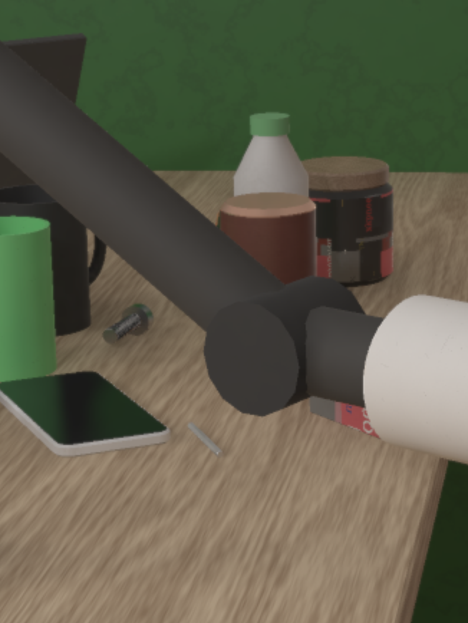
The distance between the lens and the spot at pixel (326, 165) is 1765 millimetres.
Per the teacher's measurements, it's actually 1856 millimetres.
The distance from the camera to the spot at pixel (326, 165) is 1856 millimetres.
